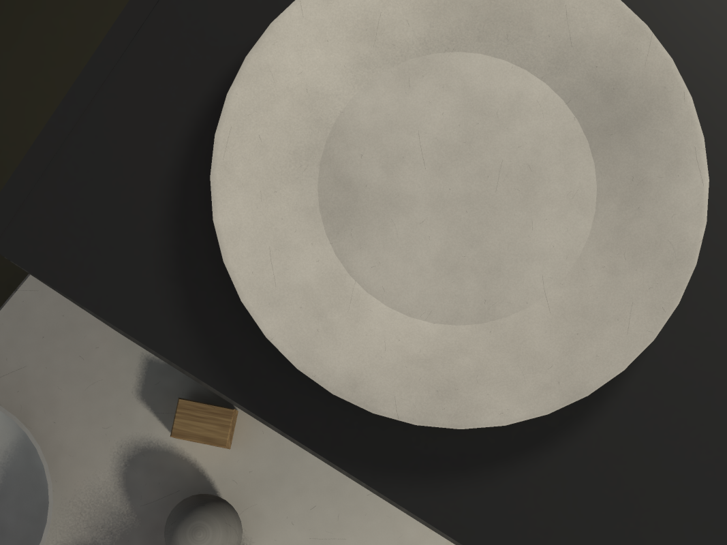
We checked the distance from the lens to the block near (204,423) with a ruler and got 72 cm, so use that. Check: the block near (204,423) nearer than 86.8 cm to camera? yep
